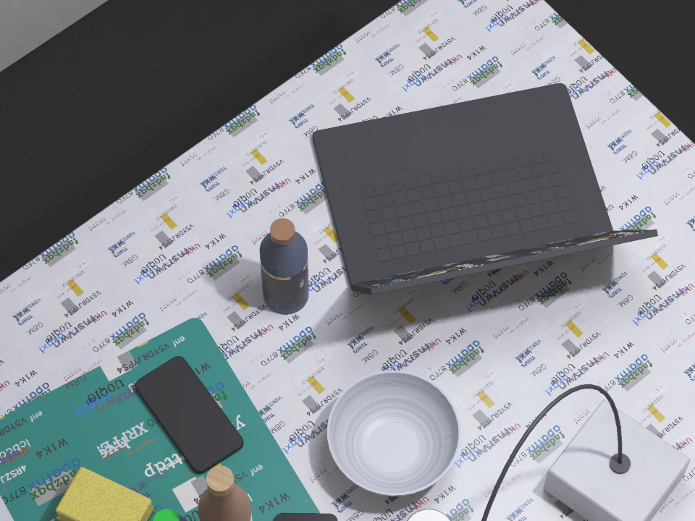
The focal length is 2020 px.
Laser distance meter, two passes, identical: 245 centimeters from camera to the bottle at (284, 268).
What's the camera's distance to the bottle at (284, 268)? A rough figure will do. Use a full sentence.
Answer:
The bottle at (284, 268) sits 245 centimeters from the camera.
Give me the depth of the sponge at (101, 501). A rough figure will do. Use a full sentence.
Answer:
The distance from the camera to the sponge at (101, 501) is 241 centimeters.
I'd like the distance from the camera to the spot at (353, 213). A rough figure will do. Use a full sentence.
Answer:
The depth of the spot at (353, 213) is 262 centimeters.
